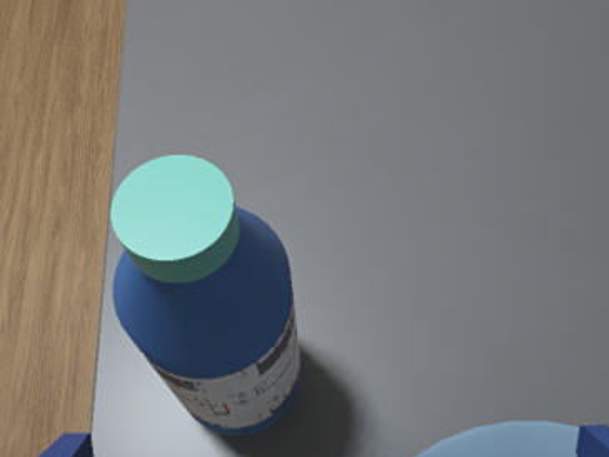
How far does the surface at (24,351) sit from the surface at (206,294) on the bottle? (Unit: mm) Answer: 1231 millimeters
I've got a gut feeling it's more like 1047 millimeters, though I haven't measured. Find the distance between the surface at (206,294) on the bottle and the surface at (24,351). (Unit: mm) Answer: 1231 millimeters
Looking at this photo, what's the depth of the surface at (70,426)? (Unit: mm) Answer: 1184 millimeters
